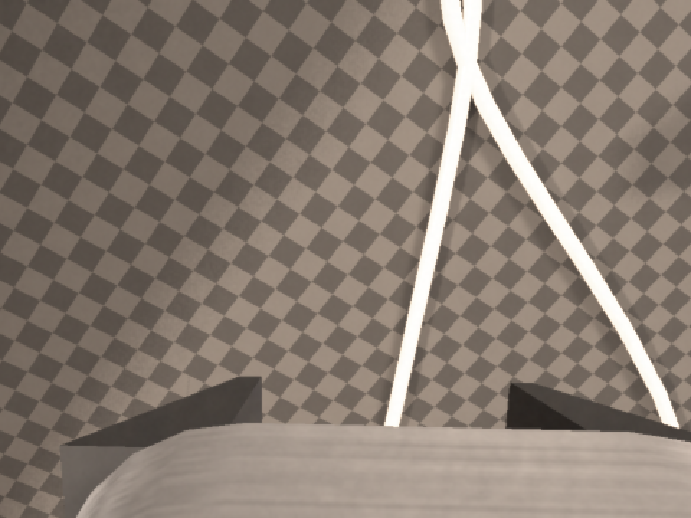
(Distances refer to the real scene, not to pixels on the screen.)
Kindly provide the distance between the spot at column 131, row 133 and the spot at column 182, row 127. 0.6 inches
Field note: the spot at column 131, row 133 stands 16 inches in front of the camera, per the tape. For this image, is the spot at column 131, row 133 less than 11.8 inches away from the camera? no
